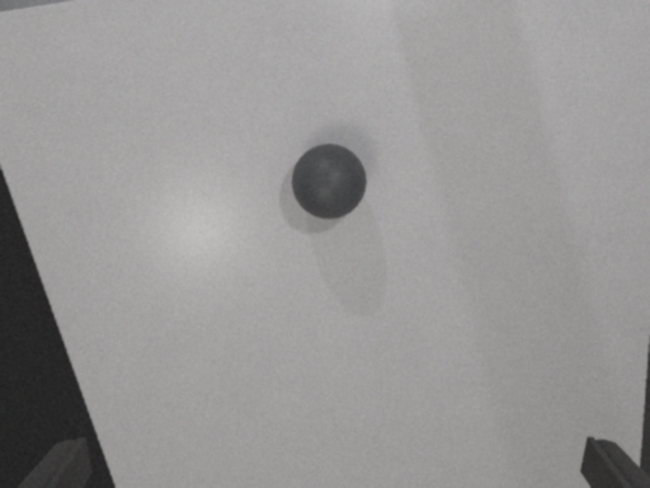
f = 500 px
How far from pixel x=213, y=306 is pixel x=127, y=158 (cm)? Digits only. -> 14
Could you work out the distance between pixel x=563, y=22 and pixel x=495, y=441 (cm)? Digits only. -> 38
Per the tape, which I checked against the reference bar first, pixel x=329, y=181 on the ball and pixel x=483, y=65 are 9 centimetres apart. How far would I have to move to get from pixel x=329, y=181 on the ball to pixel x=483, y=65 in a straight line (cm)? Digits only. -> 9
